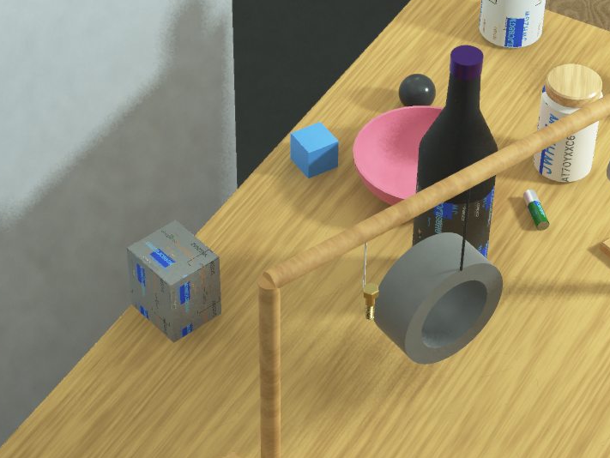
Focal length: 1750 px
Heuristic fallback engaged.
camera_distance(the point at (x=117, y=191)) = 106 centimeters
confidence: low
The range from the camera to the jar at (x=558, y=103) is 184 centimeters.
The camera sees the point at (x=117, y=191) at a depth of 235 centimeters.
